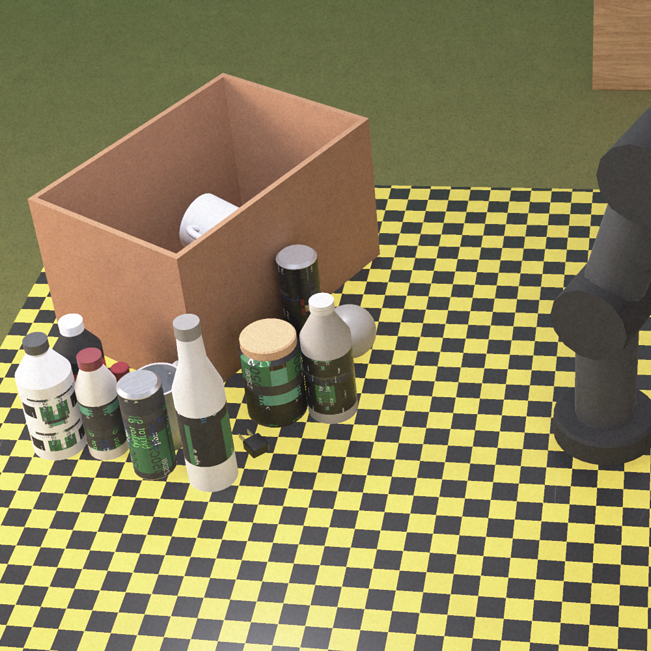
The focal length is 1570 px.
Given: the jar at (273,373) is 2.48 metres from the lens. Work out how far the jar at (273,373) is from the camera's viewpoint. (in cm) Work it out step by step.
Depth = 248.0 cm (given)
So the depth is 248.0 cm.
